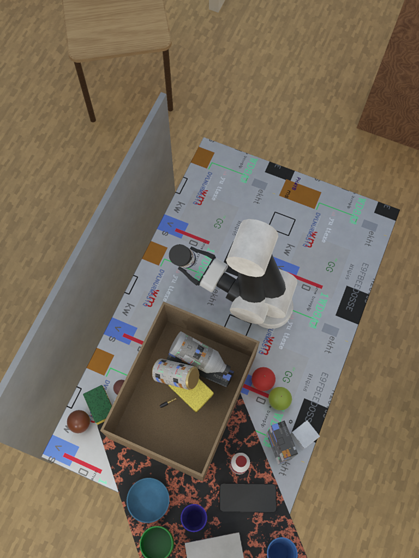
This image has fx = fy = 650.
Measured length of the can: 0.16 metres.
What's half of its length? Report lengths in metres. It works out to 0.08 metres.
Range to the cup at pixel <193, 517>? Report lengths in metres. Depth: 2.16 metres.
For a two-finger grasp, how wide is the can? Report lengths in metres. 0.08 metres
